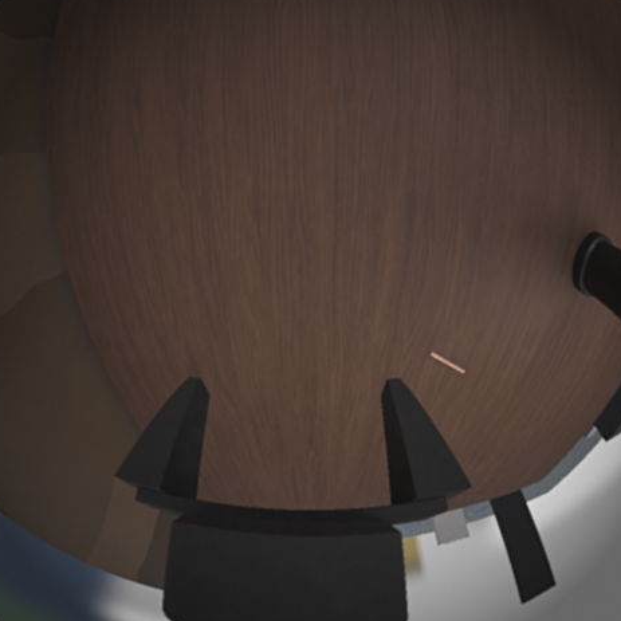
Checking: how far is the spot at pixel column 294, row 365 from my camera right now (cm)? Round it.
Approx. 31 centimetres
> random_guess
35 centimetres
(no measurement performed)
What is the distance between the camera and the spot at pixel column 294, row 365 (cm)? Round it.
Approx. 31 centimetres
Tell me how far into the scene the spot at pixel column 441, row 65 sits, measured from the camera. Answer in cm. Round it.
Approx. 15 centimetres
